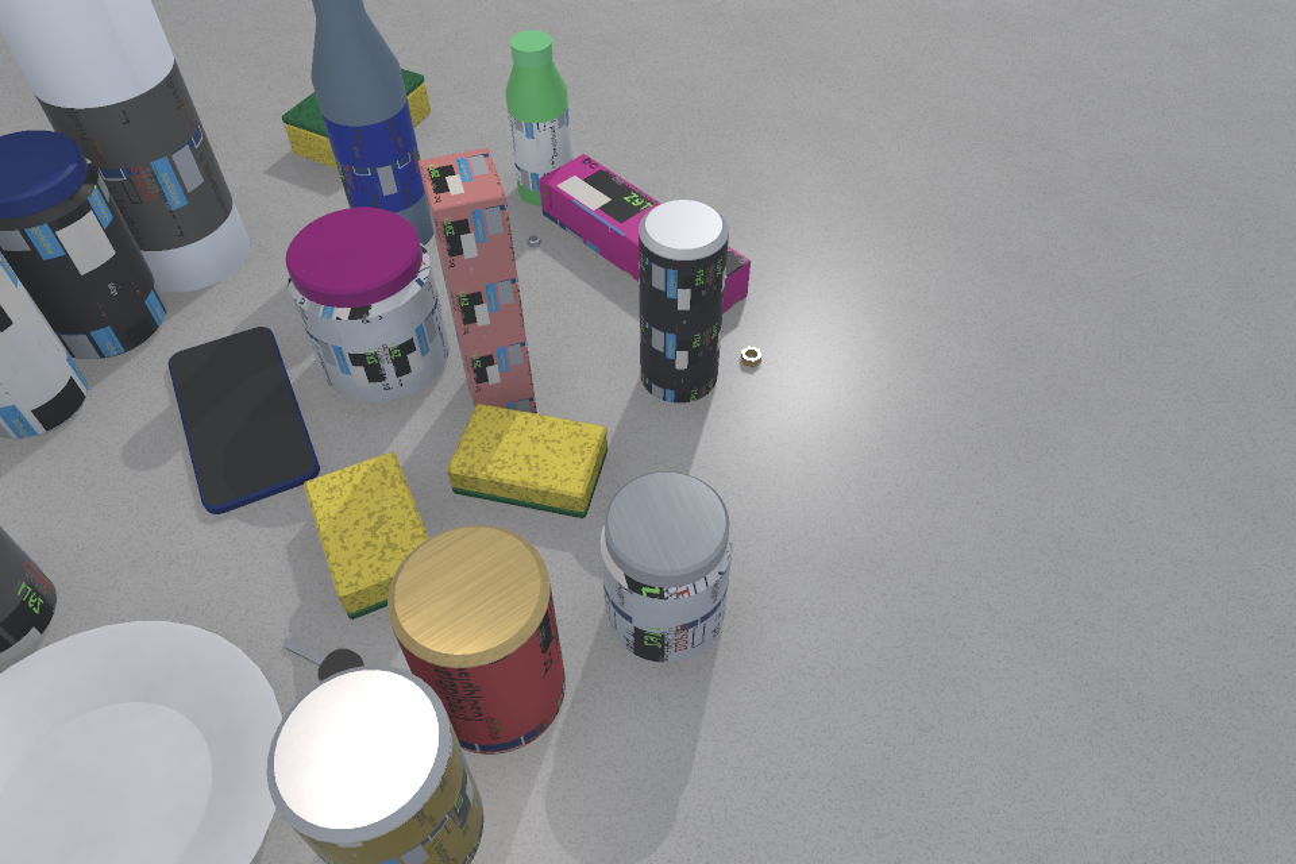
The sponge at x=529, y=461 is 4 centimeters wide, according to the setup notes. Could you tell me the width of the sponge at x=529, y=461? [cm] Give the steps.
Actual span: about 4.0 cm (given)
There's nothing to calculate: the width is 4.0 cm.
